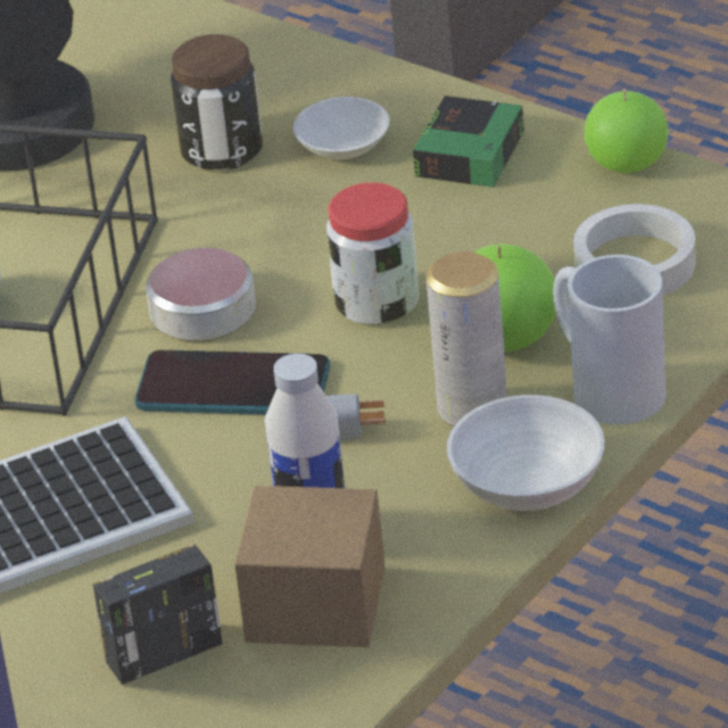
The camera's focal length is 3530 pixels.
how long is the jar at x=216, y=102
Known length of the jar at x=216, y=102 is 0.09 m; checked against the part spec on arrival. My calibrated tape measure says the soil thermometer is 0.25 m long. 0.09 m.
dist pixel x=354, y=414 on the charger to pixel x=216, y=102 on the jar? Around 0.3 m.
